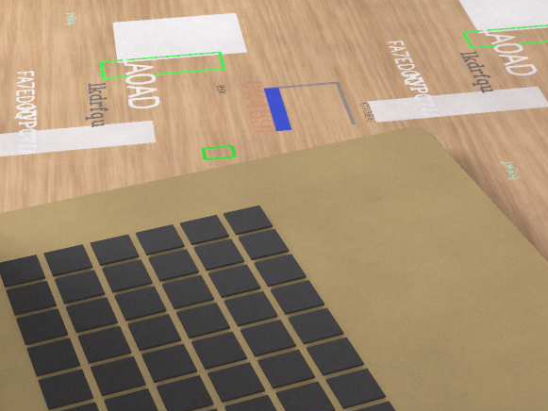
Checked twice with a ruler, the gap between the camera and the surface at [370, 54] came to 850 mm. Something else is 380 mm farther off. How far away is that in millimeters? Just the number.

1230

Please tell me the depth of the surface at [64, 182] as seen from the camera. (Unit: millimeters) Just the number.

735

